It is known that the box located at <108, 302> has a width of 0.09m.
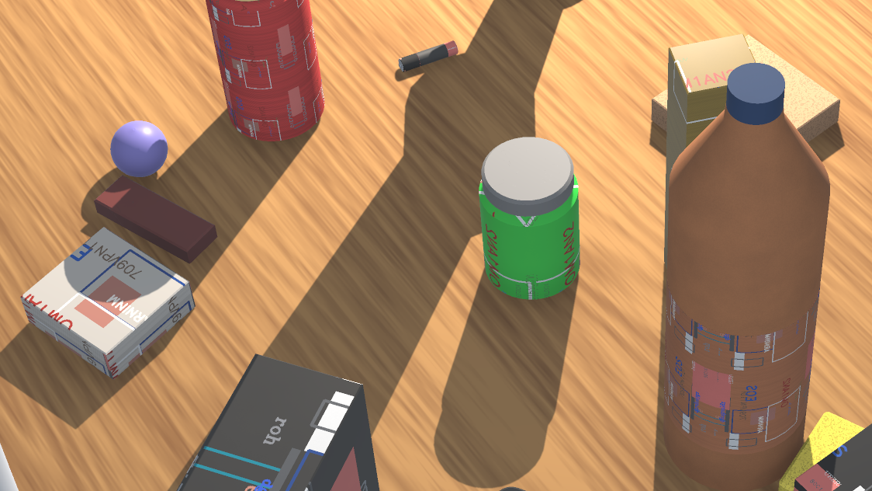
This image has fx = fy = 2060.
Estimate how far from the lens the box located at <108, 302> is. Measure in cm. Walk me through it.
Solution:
True size ≈ 9.0 cm (as stated)
Edges: (61, 343), (155, 259)
Size in pixels = √((155 - 61)² + (343 - 259)²) = 126 px
Distance from the camera = focal length · true size / size in pixels = 2060 · 9.0 / 126 = 147.1 cm
